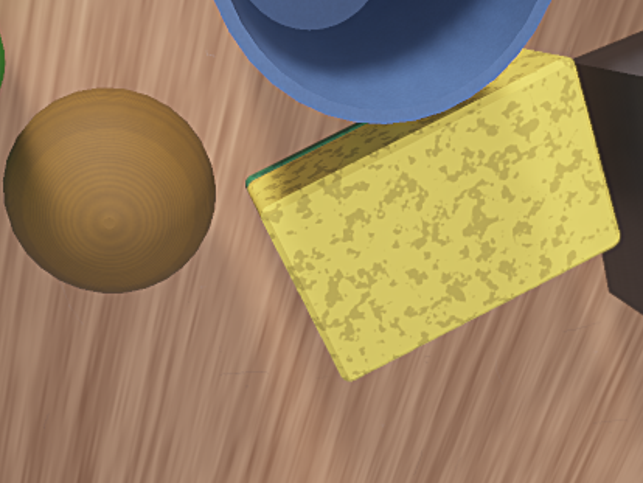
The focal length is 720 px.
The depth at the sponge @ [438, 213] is 21.7 cm.
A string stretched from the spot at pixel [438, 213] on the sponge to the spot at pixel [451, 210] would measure 0.4 cm.
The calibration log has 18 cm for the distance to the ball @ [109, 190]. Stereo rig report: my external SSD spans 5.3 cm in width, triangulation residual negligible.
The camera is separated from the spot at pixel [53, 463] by 26.6 cm.
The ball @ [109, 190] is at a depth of 18 cm.
